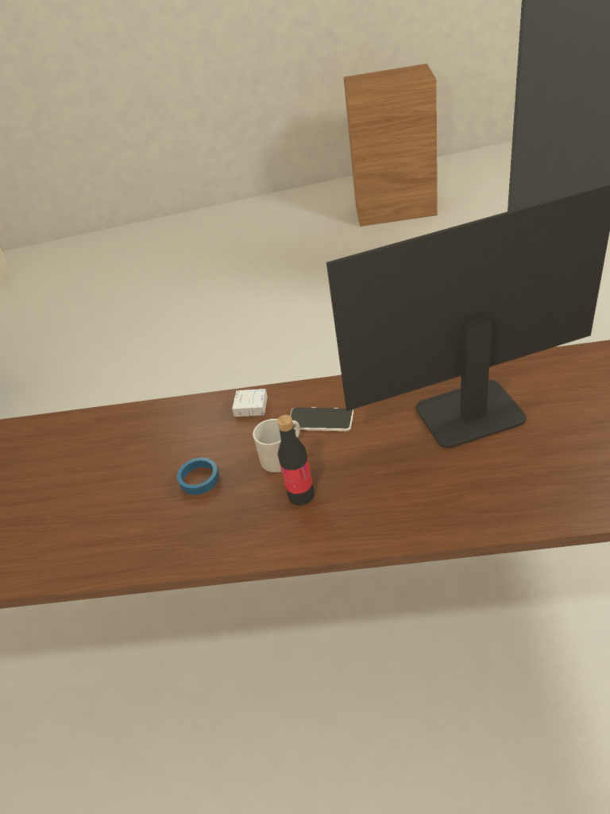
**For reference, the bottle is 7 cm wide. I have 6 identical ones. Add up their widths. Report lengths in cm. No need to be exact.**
42 cm.

